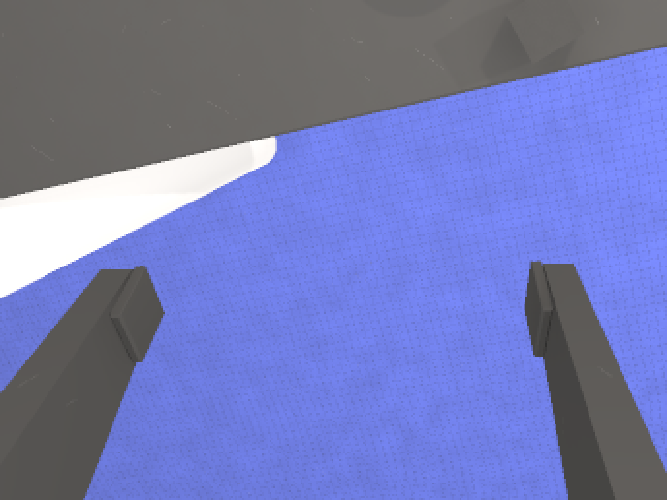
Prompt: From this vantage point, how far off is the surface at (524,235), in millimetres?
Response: Roughly 1087 millimeters

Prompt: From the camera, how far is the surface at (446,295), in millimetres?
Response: Roughly 1174 millimeters

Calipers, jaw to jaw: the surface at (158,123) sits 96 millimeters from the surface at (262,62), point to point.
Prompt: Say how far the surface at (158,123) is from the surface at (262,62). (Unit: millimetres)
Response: 96 millimeters

